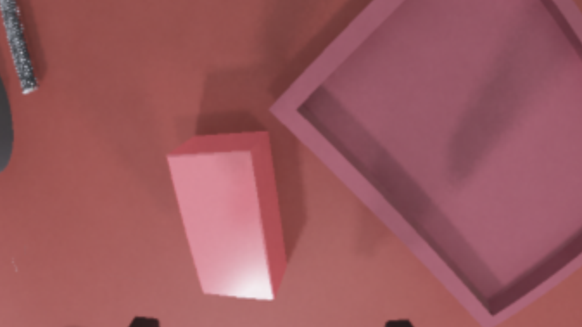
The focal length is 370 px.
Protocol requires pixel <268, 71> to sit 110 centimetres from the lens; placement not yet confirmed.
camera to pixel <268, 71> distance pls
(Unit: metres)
Roughly 0.132 metres

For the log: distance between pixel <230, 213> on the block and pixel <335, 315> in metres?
Roughly 0.081 metres

